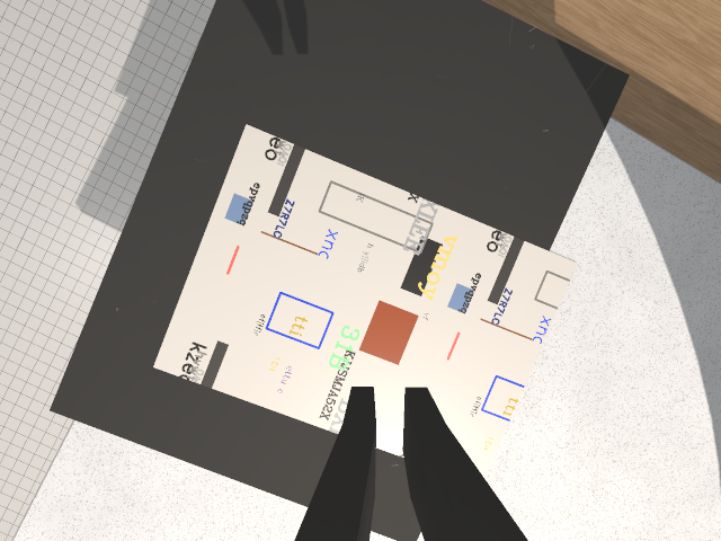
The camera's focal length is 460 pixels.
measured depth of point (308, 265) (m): 0.375
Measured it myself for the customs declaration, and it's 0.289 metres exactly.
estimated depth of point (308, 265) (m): 0.289
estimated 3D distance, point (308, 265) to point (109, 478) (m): 0.186
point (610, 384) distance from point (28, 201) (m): 0.843
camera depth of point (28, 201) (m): 0.736
